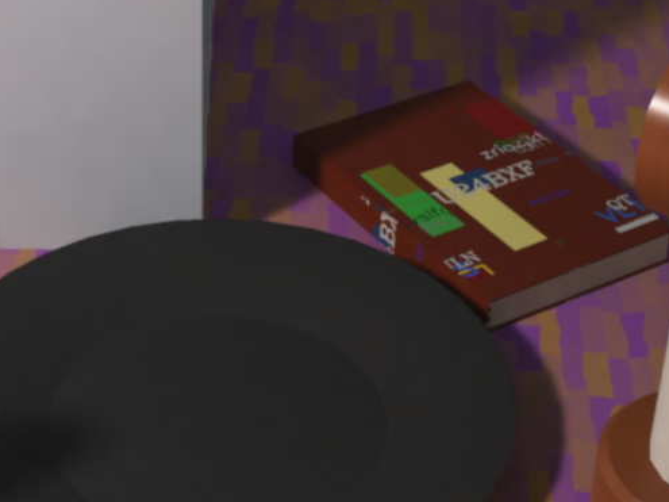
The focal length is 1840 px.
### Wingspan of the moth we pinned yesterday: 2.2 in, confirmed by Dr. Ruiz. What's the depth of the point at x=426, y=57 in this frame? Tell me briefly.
Roughly 43.6 in from the viewpoint.

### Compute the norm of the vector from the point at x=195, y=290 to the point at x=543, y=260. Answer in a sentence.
That's roughly 6.8 in.

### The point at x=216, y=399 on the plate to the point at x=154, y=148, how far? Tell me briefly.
roughly 5.4 in

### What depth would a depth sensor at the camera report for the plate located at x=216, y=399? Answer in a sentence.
Its depth is about 32.9 in.

